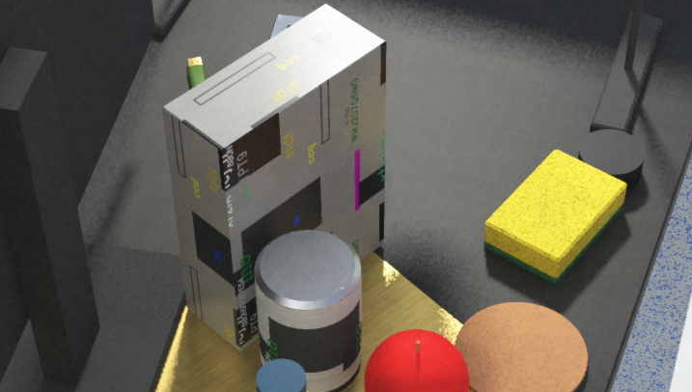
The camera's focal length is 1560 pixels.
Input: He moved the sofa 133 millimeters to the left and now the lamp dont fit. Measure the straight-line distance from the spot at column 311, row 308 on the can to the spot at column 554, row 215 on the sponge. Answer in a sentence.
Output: The straight-line distance between the spot at column 311, row 308 on the can and the spot at column 554, row 215 on the sponge is 258 millimeters.
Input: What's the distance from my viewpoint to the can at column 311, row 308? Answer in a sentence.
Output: The distance from the camera to the can at column 311, row 308 is 1056 millimeters.
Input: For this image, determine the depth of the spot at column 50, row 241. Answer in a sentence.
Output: The scene depth at the spot at column 50, row 241 is 1032 millimeters.
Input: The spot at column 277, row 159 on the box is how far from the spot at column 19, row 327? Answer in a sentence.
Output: Taking depth into account, the spot at column 277, row 159 on the box and the spot at column 19, row 327 are 212 millimeters apart.
